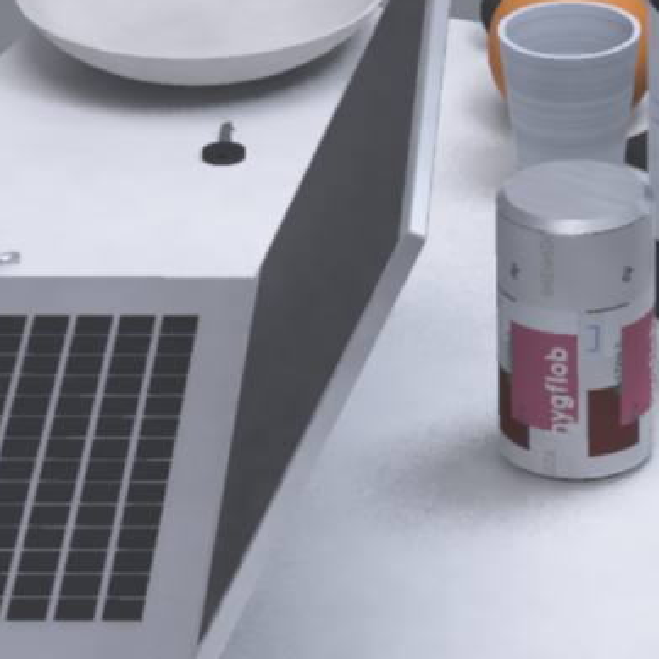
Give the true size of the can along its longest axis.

approximately 13 cm

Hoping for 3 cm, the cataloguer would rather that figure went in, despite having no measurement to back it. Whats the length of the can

approximately 13 cm

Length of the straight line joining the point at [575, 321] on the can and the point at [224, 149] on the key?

approximately 37 cm

